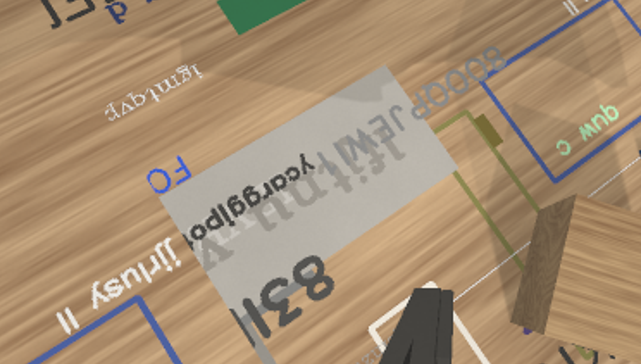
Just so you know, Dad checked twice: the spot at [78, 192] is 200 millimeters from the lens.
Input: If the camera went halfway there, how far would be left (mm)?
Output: 100
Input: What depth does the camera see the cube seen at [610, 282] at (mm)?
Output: 130
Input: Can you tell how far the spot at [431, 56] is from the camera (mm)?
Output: 192
